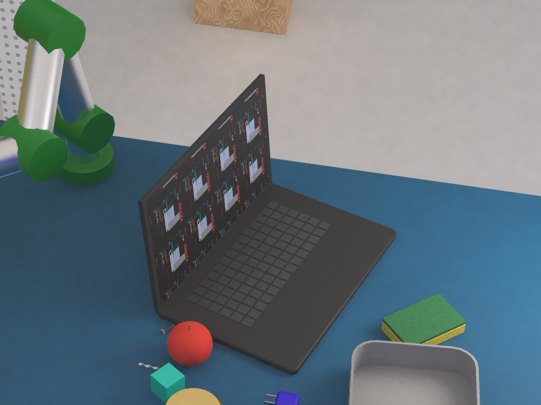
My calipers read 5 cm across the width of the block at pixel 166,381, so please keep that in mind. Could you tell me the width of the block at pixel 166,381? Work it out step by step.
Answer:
True size: about 5.0 cm (from the question)
There's nothing to calculate: the width is 5.0 cm.
